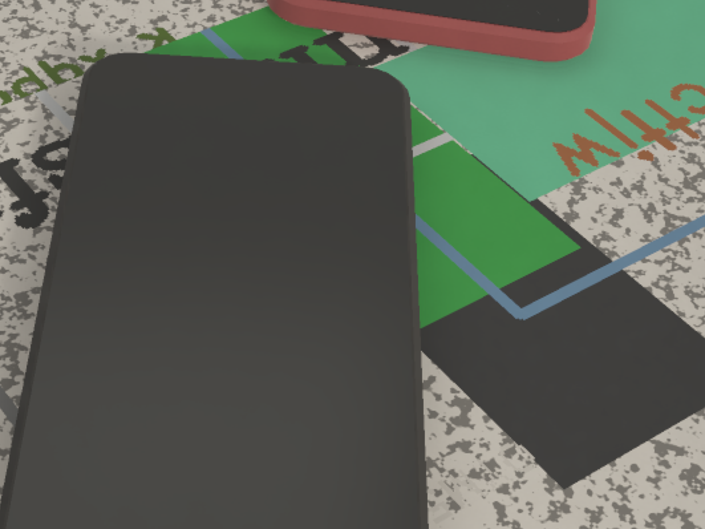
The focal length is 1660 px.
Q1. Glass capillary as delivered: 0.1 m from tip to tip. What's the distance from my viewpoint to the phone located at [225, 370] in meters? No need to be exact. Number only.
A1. 0.3

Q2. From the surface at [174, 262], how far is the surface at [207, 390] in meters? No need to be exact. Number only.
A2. 0.03

